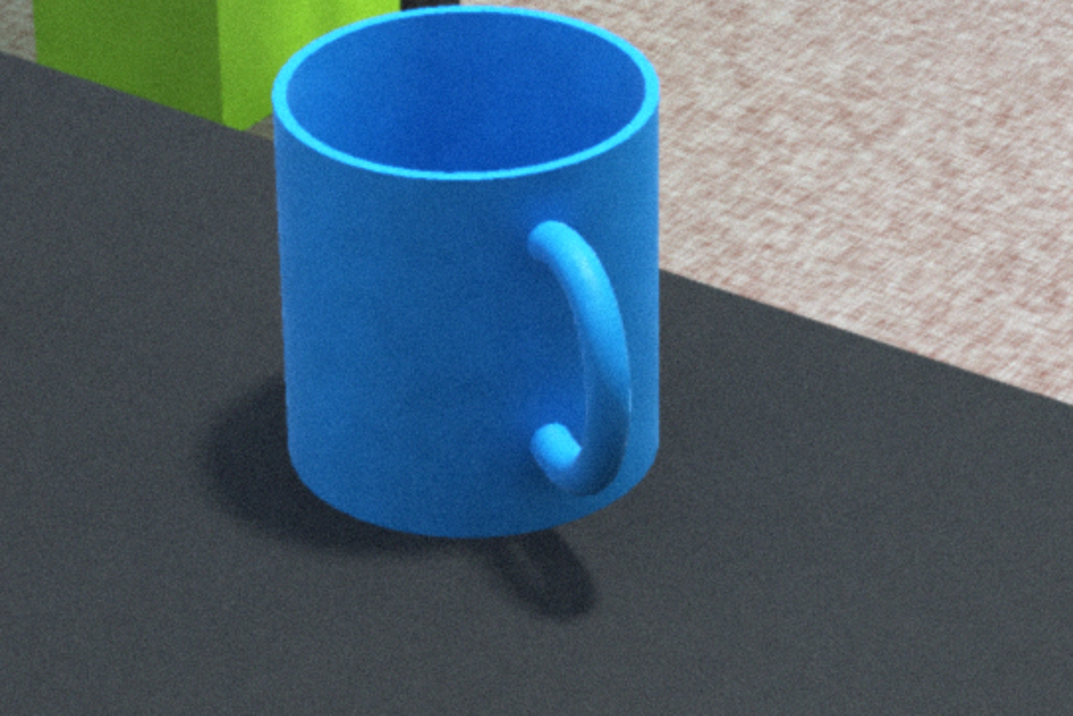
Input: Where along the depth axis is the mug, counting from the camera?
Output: The range from the camera to the mug is 0.97 meters.
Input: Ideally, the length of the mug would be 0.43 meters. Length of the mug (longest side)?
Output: The longest visible dimension of the mug is 0.13 meters.
